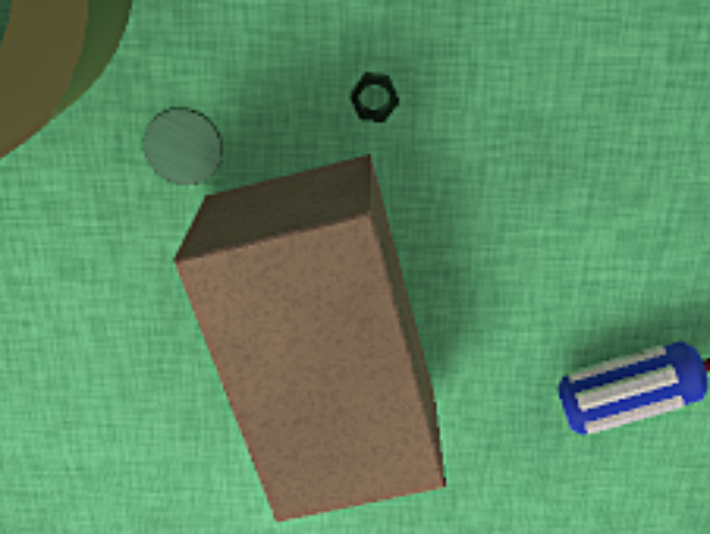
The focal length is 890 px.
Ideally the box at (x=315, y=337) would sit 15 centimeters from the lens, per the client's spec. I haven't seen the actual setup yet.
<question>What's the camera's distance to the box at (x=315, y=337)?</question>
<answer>Maybe 25 centimeters.</answer>
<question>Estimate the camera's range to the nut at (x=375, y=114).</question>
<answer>Estimated at 27 centimeters.</answer>
